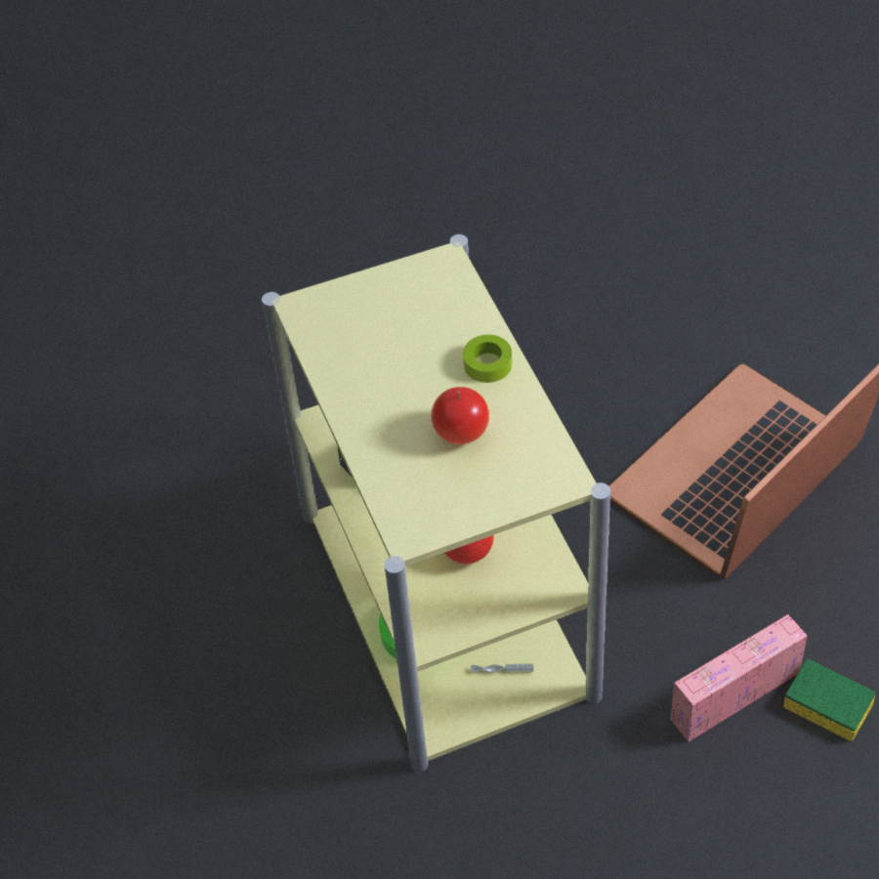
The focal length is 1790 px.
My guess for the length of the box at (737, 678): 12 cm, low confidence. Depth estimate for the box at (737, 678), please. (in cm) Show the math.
True size ≈ 19.3 cm
Endpoints: (671, 718), (806, 635)
Size in the image = √((806 - 671)² + (718 - 635)²) = 158 px
Distance from the camera = focal length × true size / size in the image = 1790 × 19.3 / 158 = 218.7 cm
